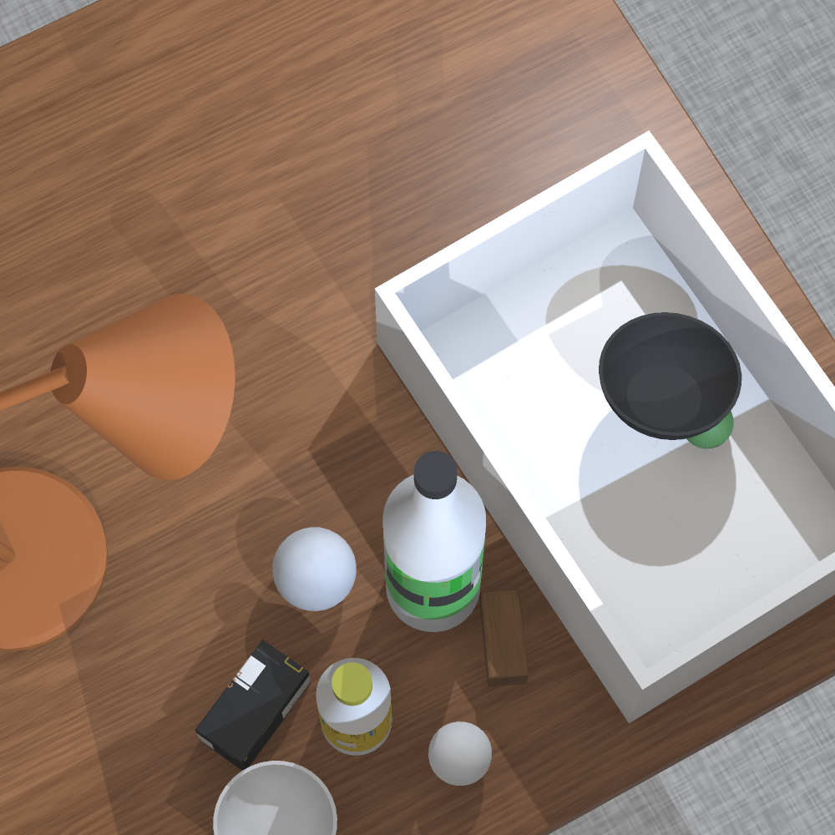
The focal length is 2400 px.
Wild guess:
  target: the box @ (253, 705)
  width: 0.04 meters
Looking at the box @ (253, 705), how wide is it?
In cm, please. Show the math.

Depth ≈ 187.1 cm
Opposite edges: (227, 686), (279, 724)
Span in pixels = √((279 − 227)² + (724 − 686)²) = 64 px
Physical span = depth × span in pixels ÷ focal length = 187.1 × 64 ÷ 2400 = 5.0 cm
